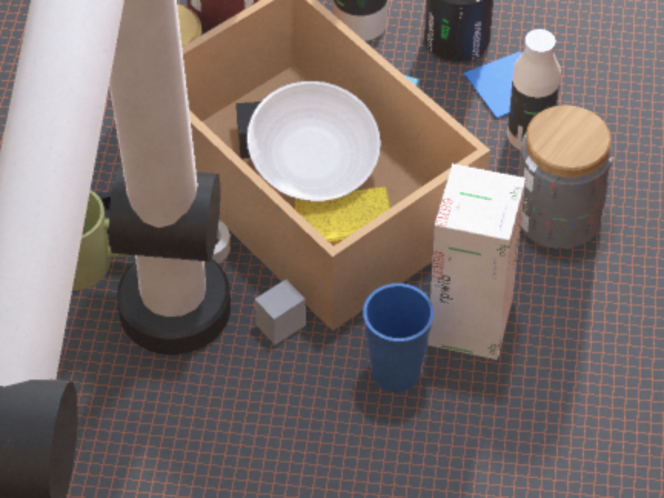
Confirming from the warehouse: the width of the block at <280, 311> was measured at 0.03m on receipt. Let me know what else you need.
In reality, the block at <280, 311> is 0.03m wide.
